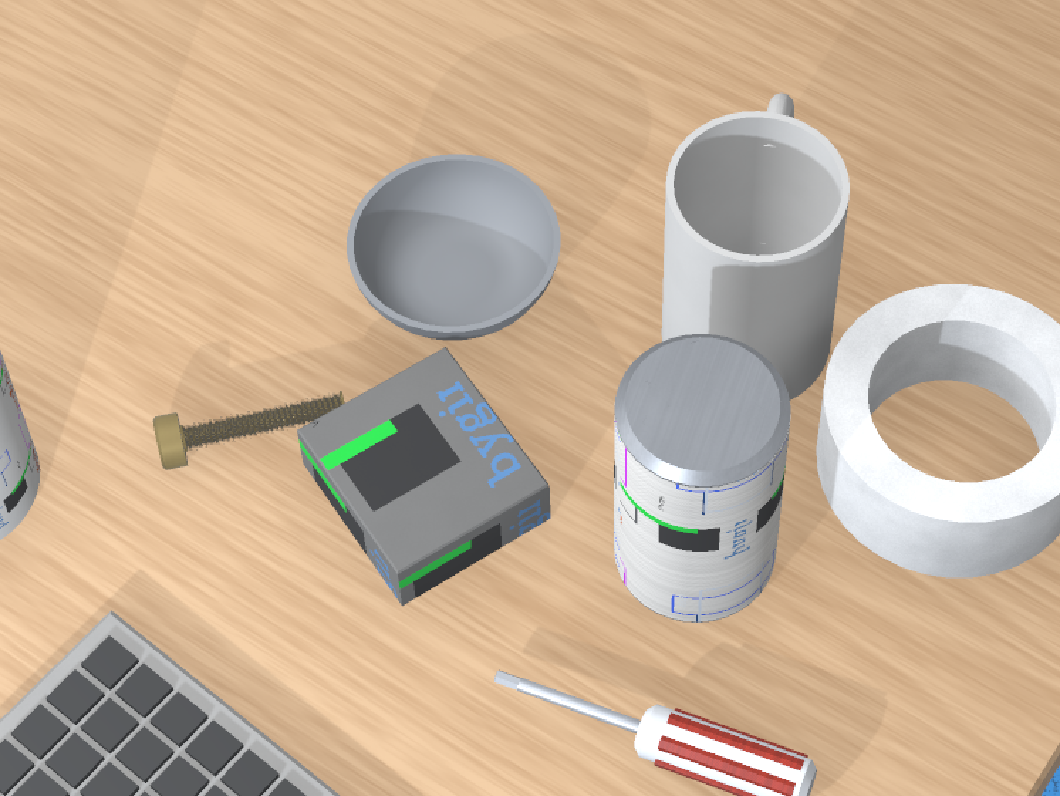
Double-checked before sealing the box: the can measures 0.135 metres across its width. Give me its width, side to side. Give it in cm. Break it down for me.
Real size = 13.5 cm (as stated)
There's nothing to calculate: the width is 13.5 cm.
